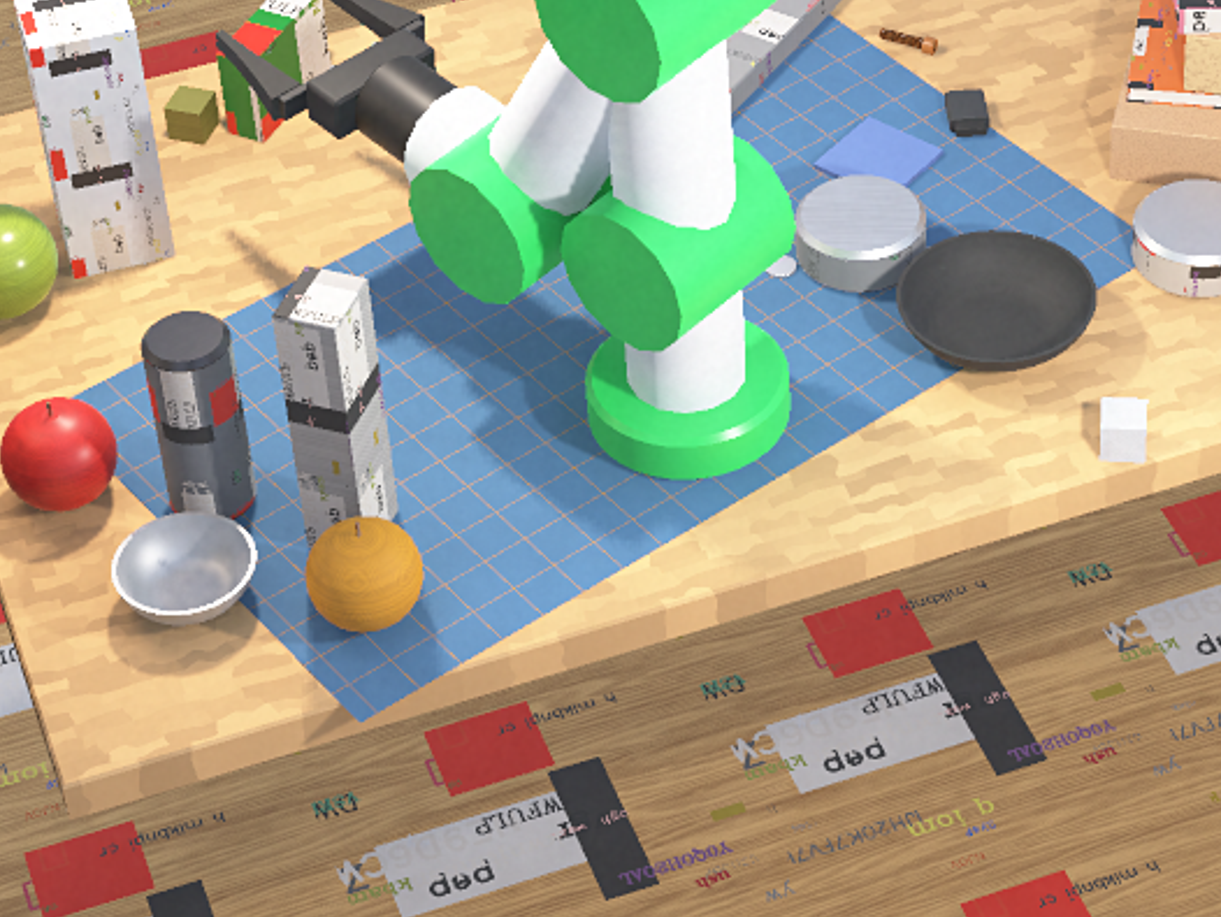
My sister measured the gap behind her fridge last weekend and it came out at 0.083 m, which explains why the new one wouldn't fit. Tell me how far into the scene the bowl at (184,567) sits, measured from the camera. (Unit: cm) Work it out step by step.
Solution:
Physical size ≈ 8.3 cm
Opposite edges: (112, 567), (254, 567)
Size in the image = 254 − 112 = 142 px
Focal length ≈ 3710 px
Distance = focal length × physical size ÷ size in the image = 3710 × 8.3 ÷ 142 = 216.9 cm
